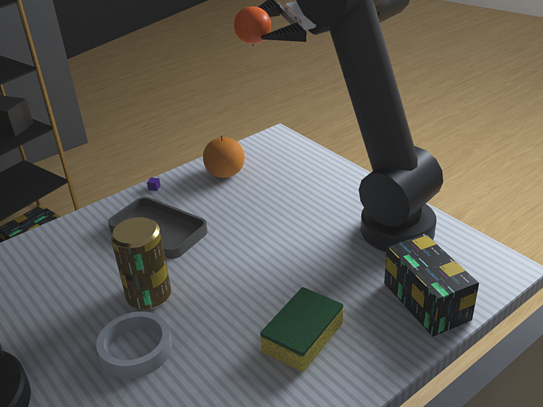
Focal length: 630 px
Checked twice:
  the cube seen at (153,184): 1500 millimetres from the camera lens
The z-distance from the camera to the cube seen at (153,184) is 1500 millimetres.
